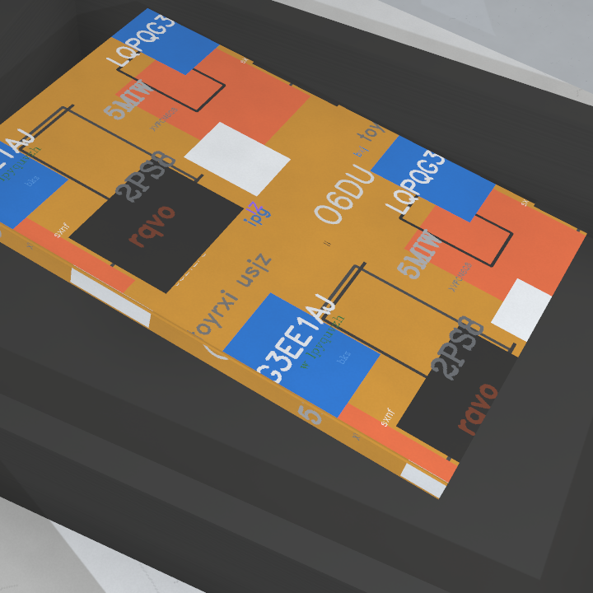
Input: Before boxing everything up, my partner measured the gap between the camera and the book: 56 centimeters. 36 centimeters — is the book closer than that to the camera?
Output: No
